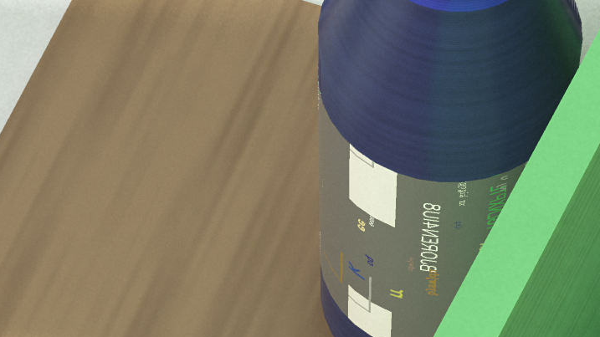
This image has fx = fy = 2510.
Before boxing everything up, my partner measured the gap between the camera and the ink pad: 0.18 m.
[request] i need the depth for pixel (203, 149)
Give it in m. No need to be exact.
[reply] 0.52
